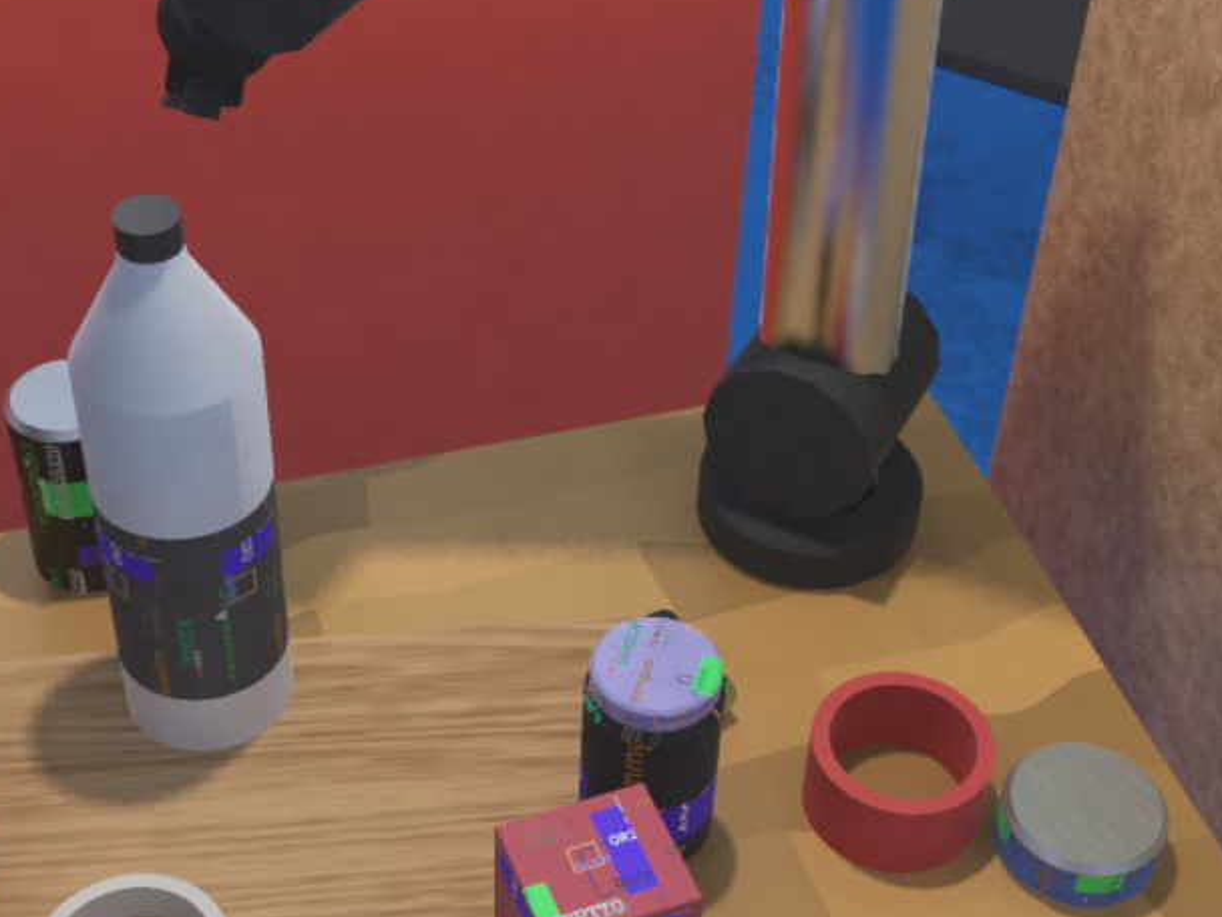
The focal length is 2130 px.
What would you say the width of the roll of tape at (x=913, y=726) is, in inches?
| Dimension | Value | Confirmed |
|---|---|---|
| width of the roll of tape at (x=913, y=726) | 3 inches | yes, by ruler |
The answer is 3 inches.
